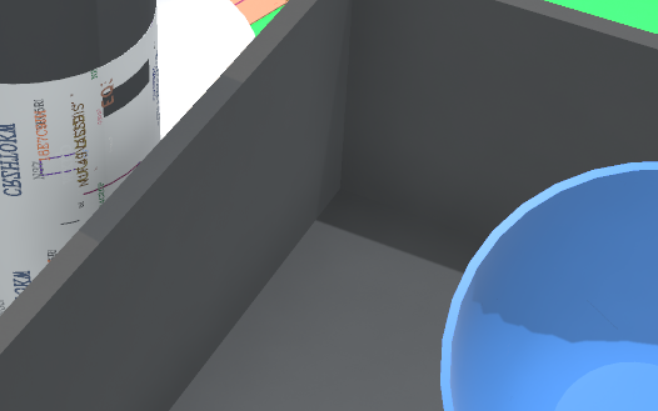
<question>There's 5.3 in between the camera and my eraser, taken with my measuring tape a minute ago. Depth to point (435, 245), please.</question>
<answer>Roughly 28.6 in from the viewpoint.</answer>
